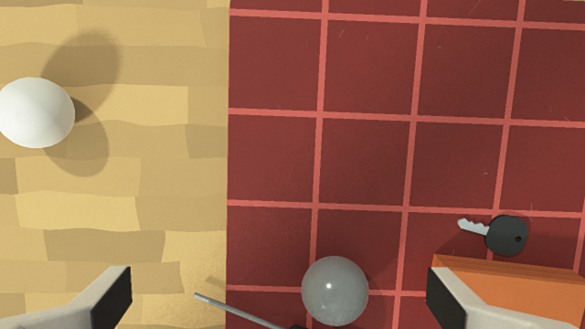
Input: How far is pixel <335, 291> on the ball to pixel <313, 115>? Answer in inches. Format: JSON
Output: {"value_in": 4}
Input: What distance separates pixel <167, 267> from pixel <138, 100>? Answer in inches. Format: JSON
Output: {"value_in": 4.1}
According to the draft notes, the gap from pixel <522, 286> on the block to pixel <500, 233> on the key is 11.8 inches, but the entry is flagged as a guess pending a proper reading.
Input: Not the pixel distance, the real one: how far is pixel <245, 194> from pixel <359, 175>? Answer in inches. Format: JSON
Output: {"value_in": 2.8}
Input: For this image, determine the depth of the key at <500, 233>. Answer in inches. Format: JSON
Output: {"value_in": 10.7}
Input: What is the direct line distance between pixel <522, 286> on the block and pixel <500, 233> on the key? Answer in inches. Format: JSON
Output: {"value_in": 1.3}
